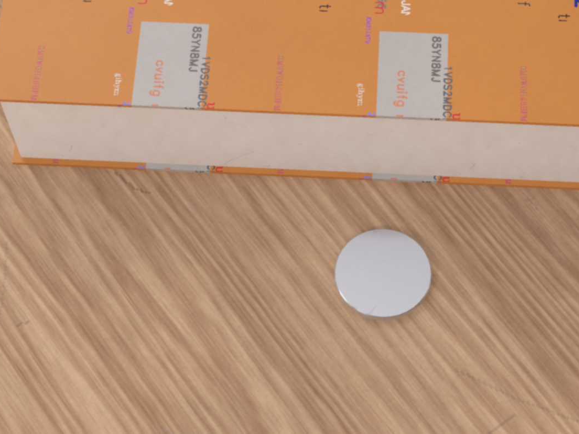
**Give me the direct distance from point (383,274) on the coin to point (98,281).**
around 6.5 centimeters

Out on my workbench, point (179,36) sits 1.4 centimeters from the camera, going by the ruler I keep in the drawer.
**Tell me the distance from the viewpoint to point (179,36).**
1.4 centimeters can't be right. It looks like about 34.2 centimeters.

